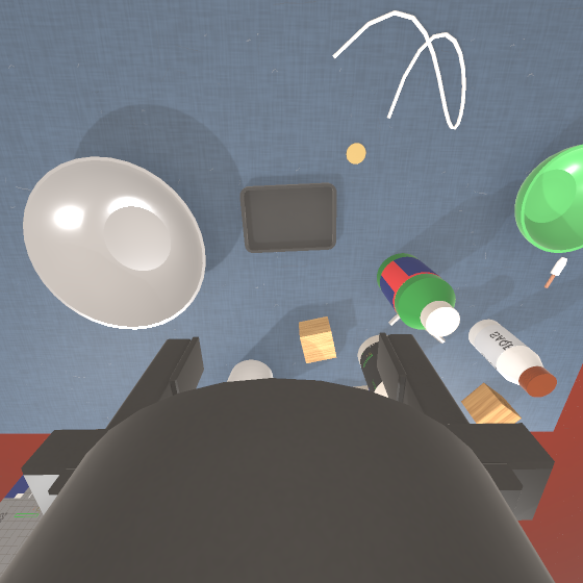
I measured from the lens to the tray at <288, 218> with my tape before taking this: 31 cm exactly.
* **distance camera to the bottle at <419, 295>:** 26 cm
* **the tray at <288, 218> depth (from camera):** 31 cm
